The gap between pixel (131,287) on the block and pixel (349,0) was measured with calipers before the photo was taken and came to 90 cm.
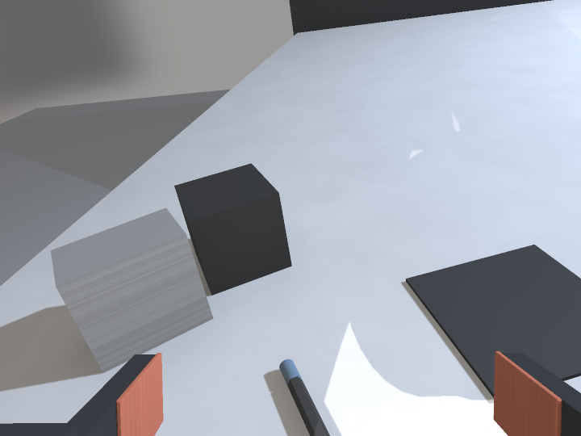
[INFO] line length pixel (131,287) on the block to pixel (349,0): 90 cm
